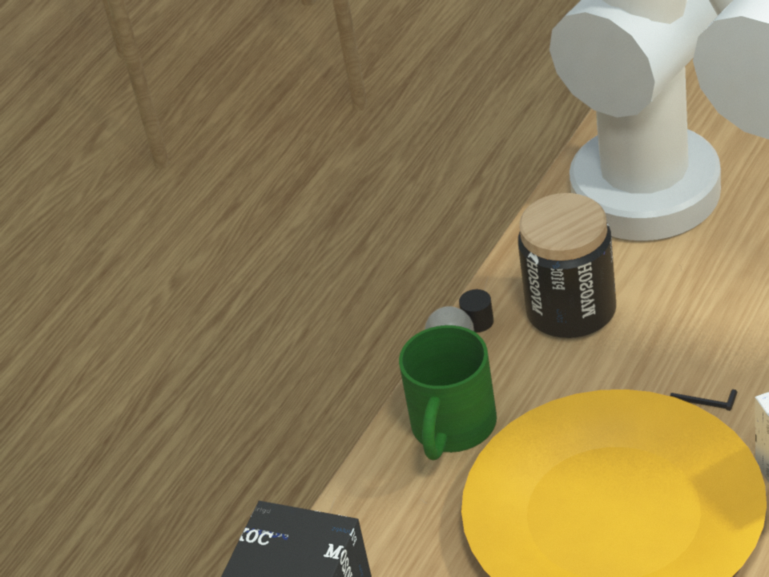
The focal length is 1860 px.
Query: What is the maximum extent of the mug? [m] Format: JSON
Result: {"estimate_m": 0.1}
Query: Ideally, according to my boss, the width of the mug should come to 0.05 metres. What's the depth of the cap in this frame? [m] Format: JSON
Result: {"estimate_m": 1.62}
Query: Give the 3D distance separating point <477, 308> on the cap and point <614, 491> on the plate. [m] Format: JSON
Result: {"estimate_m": 0.23}
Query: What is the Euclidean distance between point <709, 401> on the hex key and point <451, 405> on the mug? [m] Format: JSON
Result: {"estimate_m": 0.22}
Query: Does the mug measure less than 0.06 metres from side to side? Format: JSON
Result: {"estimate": false}
